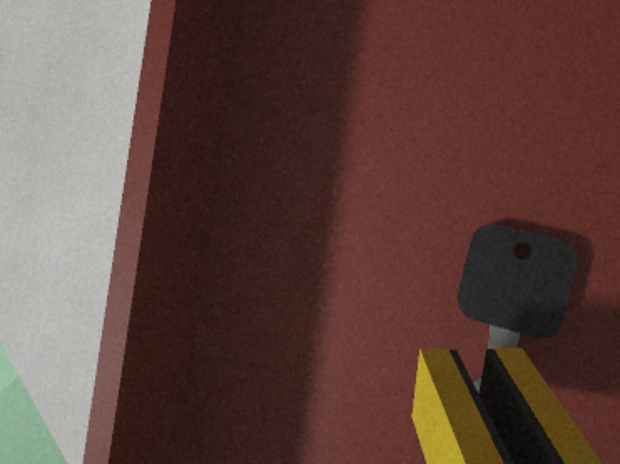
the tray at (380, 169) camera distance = 12.4 cm
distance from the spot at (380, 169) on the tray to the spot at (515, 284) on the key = 4 cm
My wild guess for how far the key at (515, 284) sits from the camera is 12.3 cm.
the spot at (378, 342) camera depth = 12.4 cm
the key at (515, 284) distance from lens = 11.3 cm
